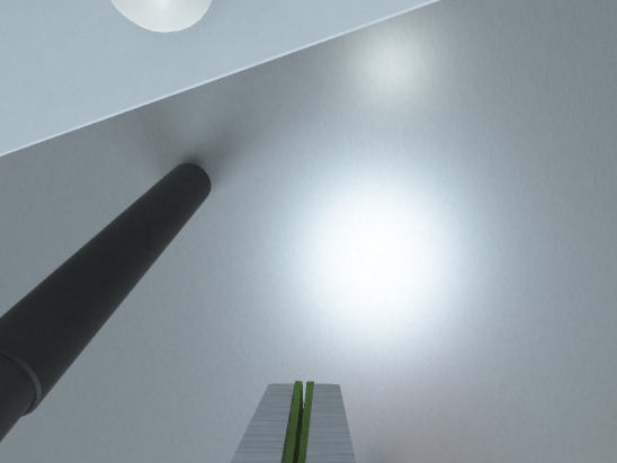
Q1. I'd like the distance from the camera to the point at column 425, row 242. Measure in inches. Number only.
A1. 43.6

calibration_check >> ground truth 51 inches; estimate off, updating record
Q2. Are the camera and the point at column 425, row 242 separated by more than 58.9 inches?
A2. no

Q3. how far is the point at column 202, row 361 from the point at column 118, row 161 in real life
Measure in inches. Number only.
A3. 23.7

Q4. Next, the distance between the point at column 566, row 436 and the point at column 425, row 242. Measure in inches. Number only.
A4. 30.2

